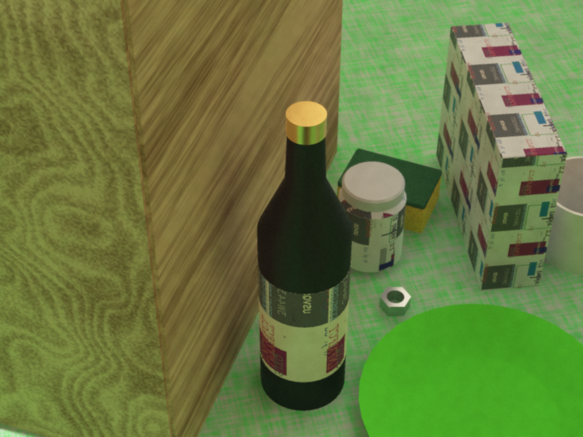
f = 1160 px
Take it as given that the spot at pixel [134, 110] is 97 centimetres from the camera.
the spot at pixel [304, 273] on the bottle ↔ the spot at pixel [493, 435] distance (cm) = 32.4
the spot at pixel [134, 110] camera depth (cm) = 97
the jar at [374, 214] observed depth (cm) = 148.4
